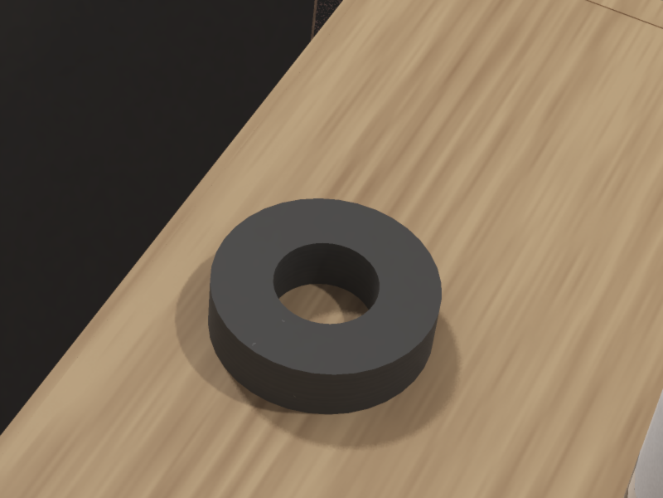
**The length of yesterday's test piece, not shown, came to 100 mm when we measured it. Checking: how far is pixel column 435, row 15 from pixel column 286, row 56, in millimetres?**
984 mm

